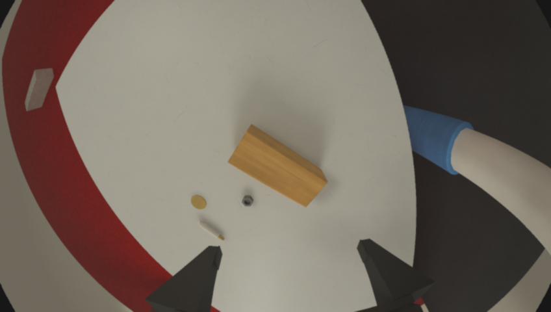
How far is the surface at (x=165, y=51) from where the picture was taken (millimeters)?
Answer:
about 174 millimetres
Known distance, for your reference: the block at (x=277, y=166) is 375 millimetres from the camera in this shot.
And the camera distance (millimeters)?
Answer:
375 millimetres
